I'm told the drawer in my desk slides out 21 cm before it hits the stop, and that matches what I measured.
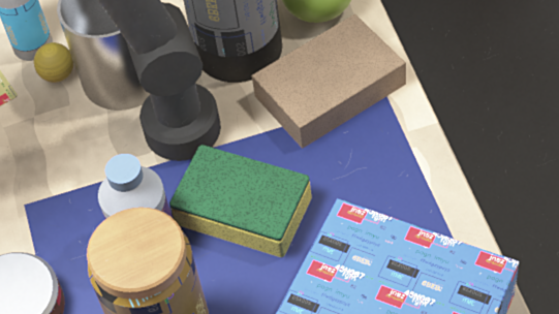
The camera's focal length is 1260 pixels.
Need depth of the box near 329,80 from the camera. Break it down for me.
Actual size ≈ 12.8 cm
Edge pixels: (271, 115), (386, 44)
Apparent size = √((386 − 271)² + (115 − 44)²) = 135 px
Depth = focal length × actual size / apparent size = 1260 × 12.8 / 135 = 119.5 cm
